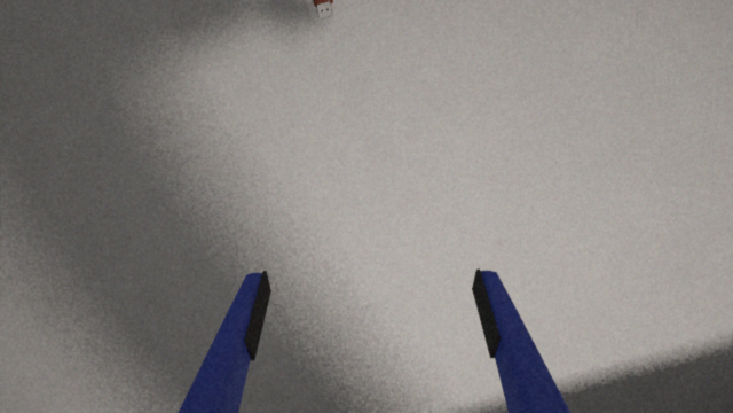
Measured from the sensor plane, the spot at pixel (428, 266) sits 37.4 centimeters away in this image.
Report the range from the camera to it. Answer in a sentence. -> The camera sees the spot at pixel (428, 266) at a depth of 37.4 centimeters.
